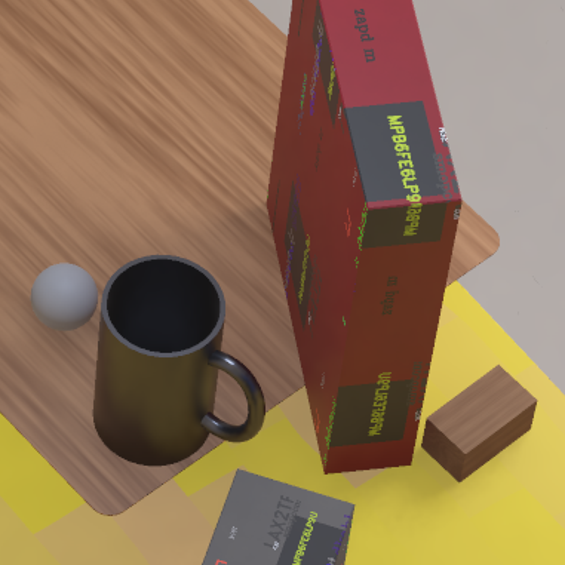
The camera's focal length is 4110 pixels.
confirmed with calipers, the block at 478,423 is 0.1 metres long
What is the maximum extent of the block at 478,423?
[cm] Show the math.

Actual size = 10.0 cm (from the question)
There's nothing to calculate: the length is 10.0 cm.
